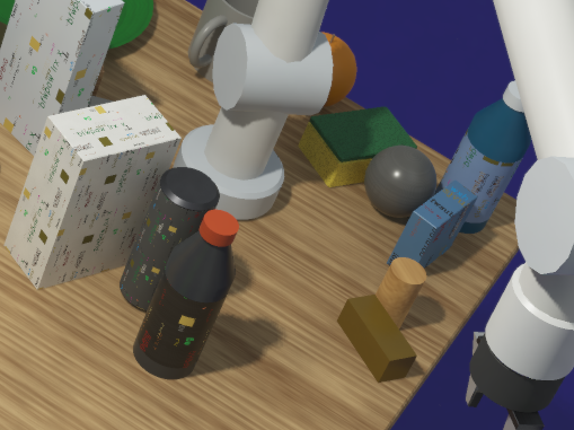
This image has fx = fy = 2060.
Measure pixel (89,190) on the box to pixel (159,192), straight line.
0.06 metres
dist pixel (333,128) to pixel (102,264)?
0.32 metres
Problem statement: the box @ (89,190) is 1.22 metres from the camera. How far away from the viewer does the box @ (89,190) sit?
1.22 metres
